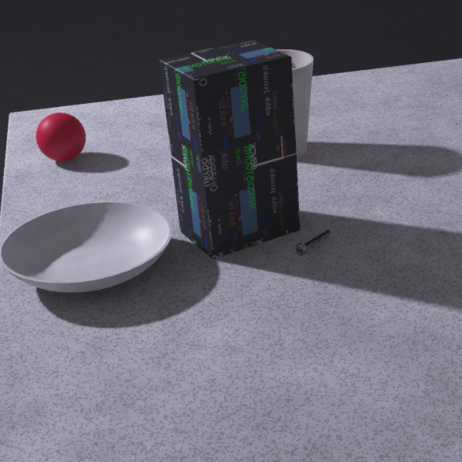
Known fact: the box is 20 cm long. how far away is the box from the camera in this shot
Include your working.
Real span: about 20.0 cm (from the question)
Opposite edges: (223, 46), (248, 247)
Apparent span = sqrt((248 - 223)^2 + (247 - 46)^2) = 203 px
Focal length: about 920 px
Distance from the camera = focal length * real span / apparent span = 920 * 20.0 / 203 = 90.6 cm
